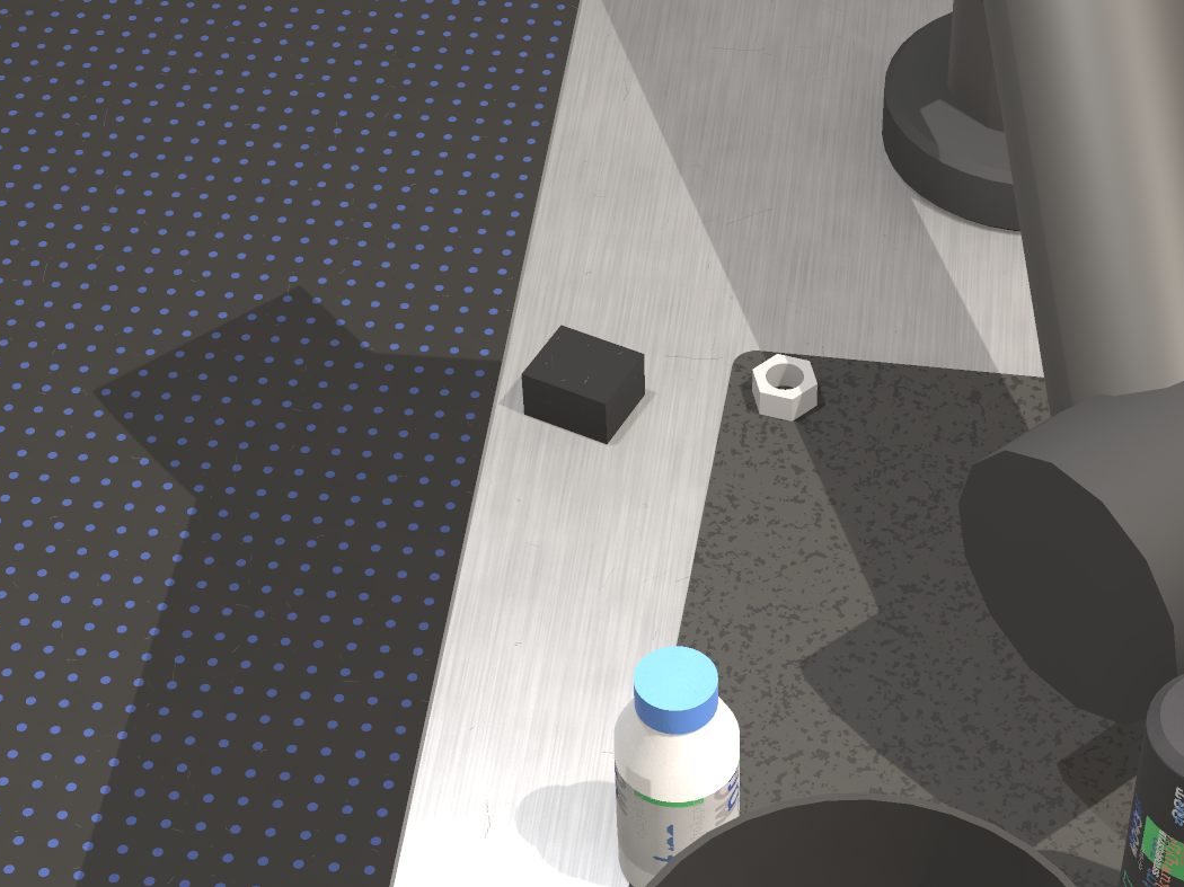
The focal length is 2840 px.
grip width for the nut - 28mm
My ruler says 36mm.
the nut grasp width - 36mm
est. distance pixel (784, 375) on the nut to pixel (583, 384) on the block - 119mm
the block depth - 1581mm
